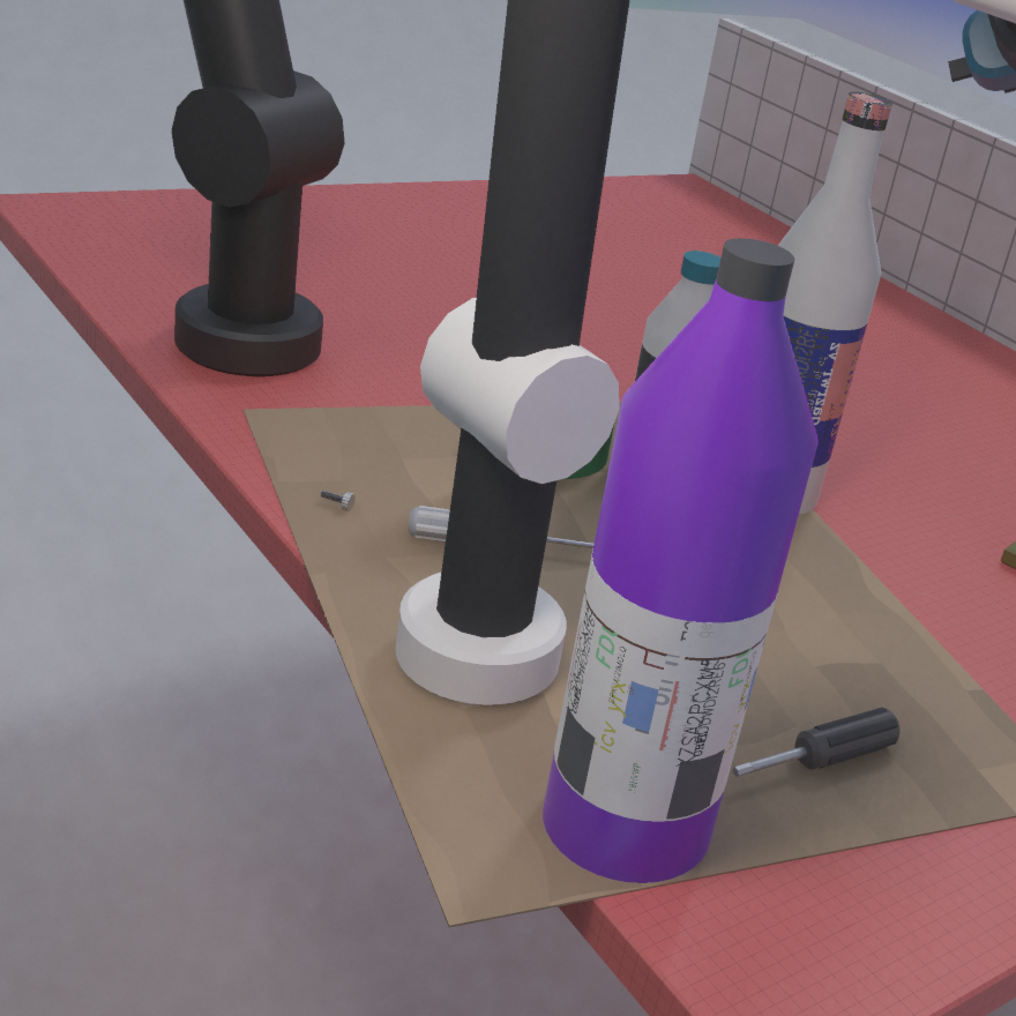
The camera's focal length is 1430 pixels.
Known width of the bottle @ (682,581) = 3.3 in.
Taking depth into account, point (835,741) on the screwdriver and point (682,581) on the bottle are 8.7 in apart.
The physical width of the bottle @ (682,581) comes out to 3.3 in.
